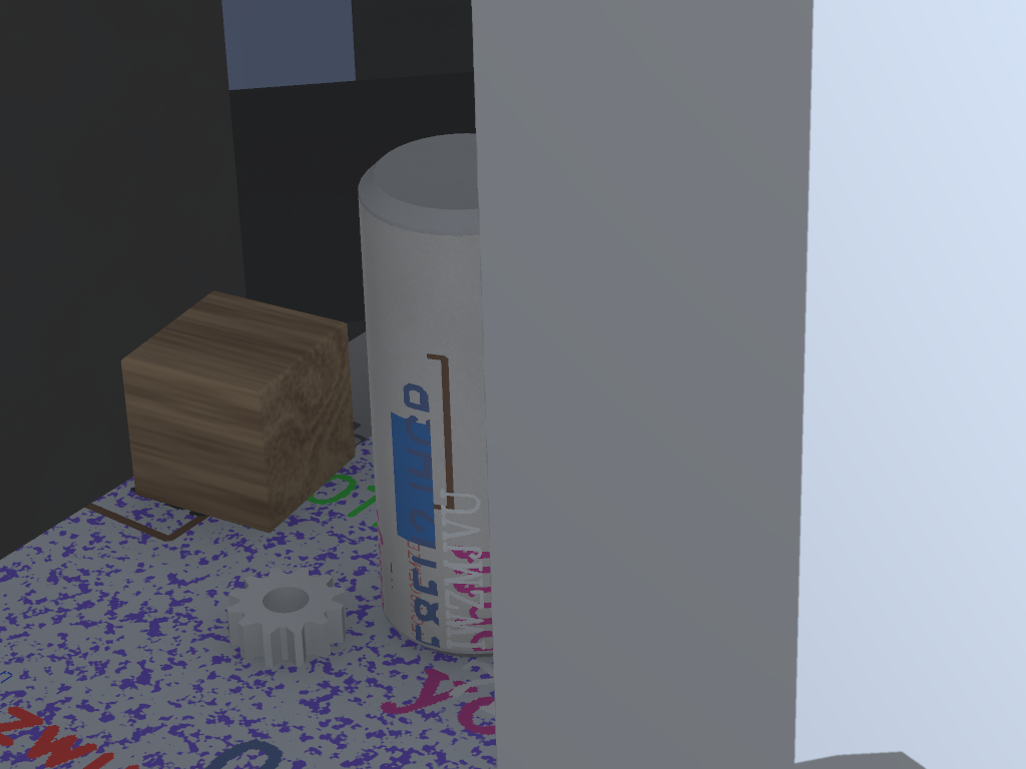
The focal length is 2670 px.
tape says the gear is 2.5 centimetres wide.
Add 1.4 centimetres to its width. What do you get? 3.9 centimetres
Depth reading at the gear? 56.1 centimetres
